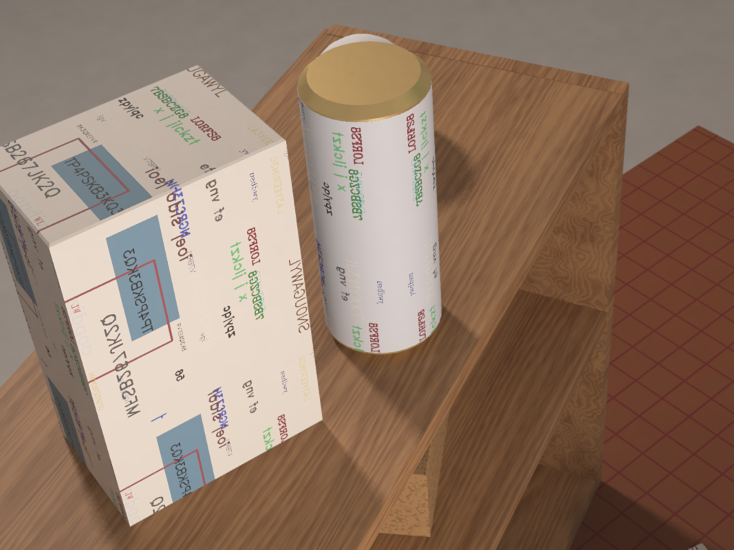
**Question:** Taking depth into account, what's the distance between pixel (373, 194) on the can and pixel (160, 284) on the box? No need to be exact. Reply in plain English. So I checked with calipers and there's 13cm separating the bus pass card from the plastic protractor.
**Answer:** Looks like 10cm.

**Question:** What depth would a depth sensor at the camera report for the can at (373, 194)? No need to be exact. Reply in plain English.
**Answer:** It's 54cm away.

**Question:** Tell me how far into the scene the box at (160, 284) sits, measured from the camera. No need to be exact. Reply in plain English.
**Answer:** Close to 49cm.

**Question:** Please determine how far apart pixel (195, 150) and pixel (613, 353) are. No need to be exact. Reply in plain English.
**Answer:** Looks like 65cm.

